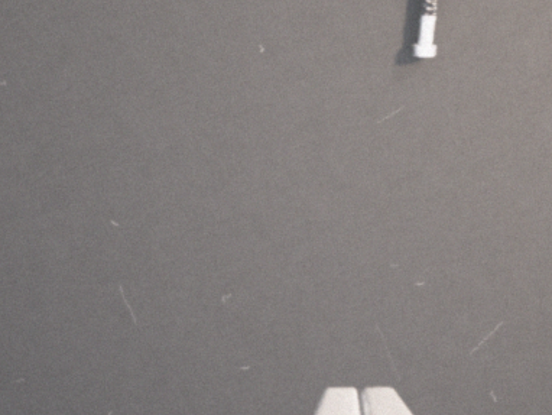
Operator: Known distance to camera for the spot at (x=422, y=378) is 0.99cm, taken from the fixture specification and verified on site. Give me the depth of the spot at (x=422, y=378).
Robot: I think there's been a mix-up: it looks like 47.1cm, not 0.99cm.
